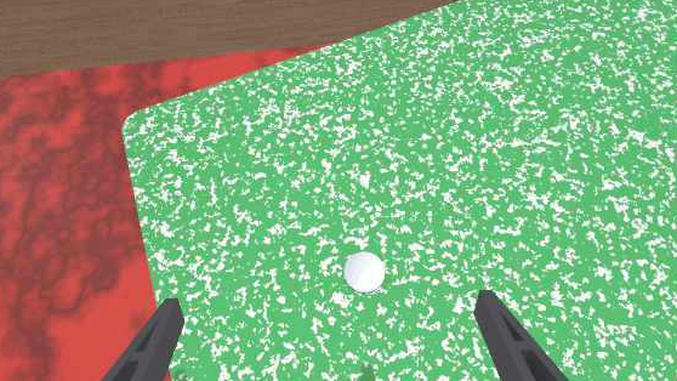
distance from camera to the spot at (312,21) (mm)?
1518 millimeters
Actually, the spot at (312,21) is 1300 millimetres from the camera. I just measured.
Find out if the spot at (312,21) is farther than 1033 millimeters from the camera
yes
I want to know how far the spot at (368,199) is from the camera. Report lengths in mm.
197 millimeters
